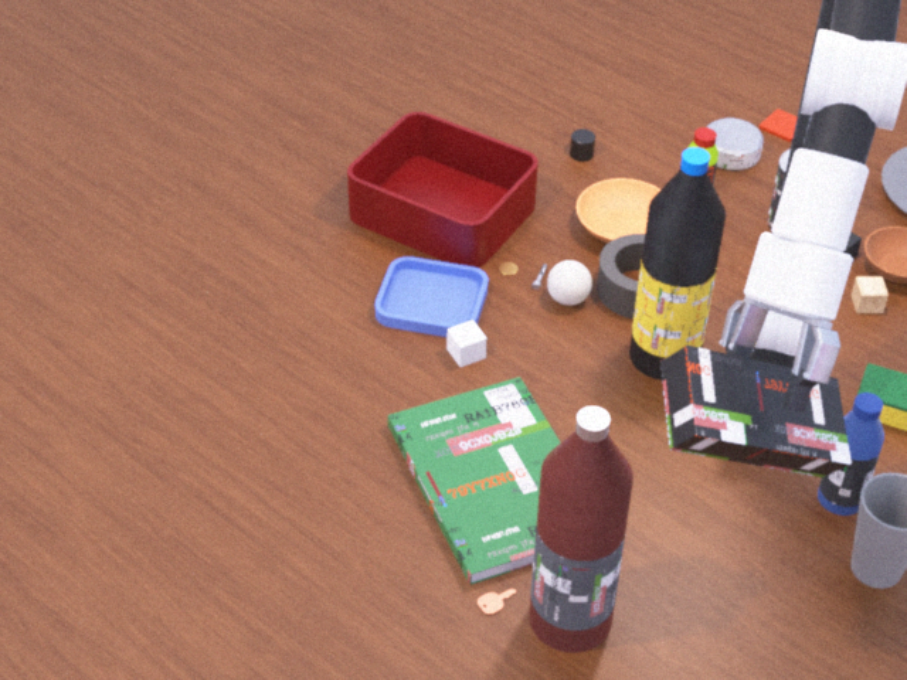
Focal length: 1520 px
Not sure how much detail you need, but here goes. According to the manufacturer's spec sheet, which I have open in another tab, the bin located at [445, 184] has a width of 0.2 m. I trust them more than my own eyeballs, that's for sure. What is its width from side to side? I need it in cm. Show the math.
Actual size: about 20.0 cm (given)
There's nothing to calculate: the width is 20.0 cm.
